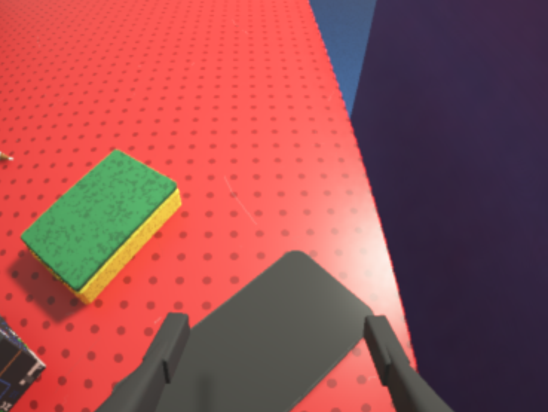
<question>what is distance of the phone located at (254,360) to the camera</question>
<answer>Close to 21.7 cm.</answer>
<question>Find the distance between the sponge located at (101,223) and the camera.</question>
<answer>The sponge located at (101,223) sits about 24.9 cm away.</answer>
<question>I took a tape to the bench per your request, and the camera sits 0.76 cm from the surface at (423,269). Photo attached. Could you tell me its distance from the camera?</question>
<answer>Roughly 68.2 cm. The 0.76 cm figure must have the wrong number or unit.</answer>
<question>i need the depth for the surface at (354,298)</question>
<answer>Somewhere near 24.5 cm.</answer>
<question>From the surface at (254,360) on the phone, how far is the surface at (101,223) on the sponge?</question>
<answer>They're about 13.5 cm apart.</answer>
